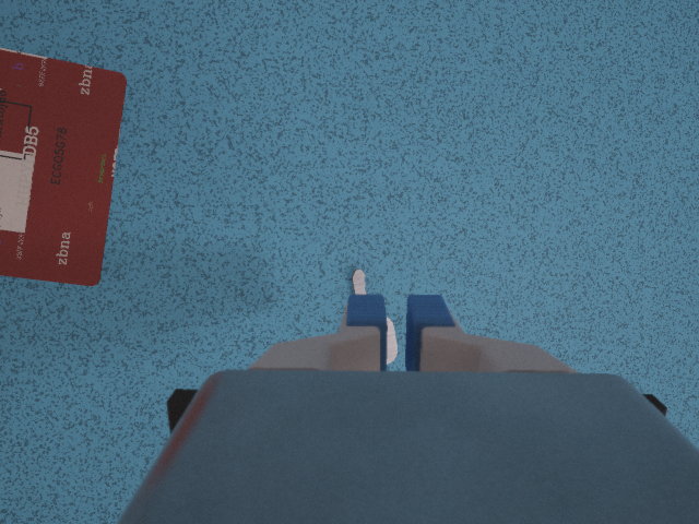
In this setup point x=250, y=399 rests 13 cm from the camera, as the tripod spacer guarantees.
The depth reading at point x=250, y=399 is 13 cm.
